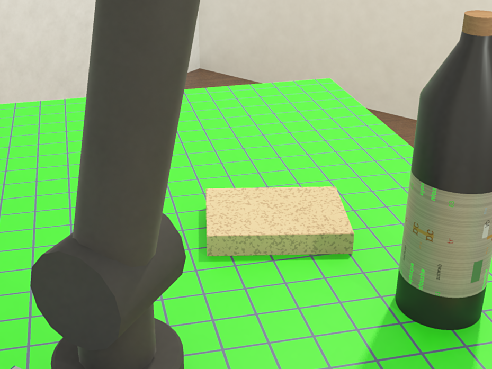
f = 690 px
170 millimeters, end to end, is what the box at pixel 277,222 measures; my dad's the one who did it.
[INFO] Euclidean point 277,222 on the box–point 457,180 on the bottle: 256 millimeters
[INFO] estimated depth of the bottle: 612 millimeters
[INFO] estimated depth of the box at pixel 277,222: 819 millimeters
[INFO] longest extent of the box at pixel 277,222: 170 millimeters
